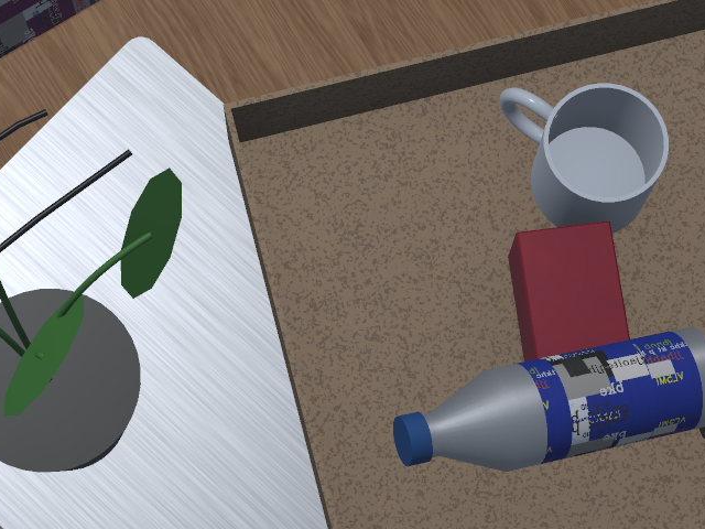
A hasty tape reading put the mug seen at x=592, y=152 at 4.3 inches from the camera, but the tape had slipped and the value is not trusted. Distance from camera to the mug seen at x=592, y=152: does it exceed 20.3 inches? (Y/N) Y
